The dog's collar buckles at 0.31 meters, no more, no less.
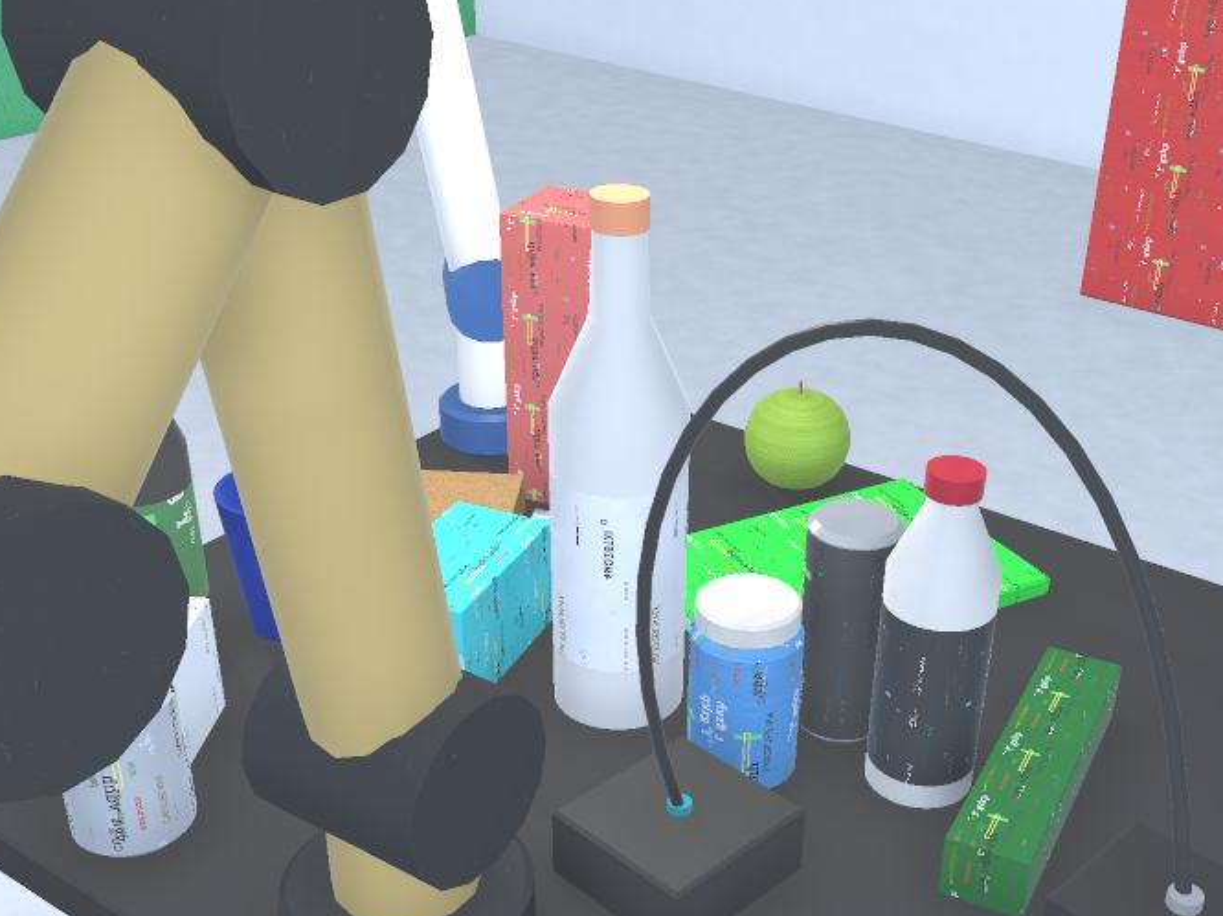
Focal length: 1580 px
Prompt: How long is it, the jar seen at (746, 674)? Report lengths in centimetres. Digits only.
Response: 10.3

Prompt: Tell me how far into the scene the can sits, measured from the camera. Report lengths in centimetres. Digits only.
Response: 85.2

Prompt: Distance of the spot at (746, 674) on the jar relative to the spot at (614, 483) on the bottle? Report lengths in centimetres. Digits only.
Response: 12.1

